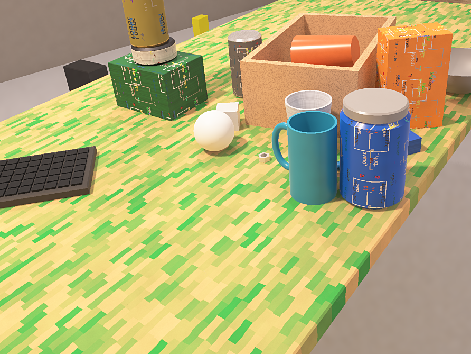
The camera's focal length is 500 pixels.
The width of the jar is 8.3 cm.
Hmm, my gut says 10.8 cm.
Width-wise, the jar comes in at 8.3 cm.
